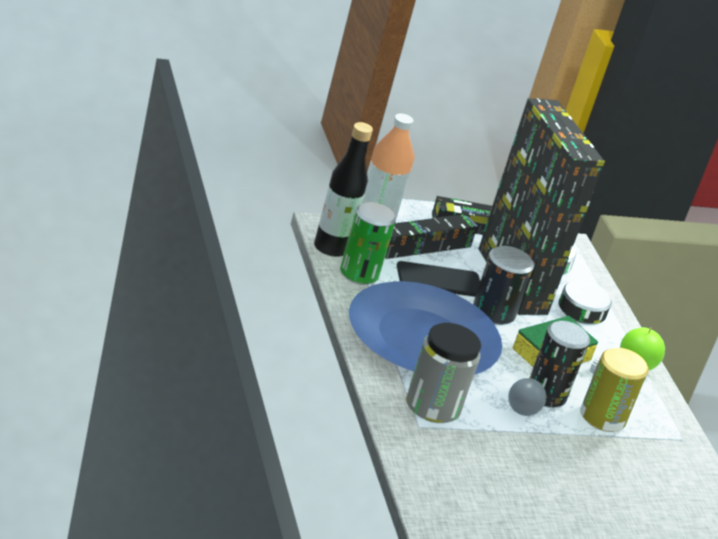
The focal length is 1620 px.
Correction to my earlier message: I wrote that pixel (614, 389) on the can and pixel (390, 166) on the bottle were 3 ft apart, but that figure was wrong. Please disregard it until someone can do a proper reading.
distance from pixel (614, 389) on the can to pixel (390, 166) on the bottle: 2 ft
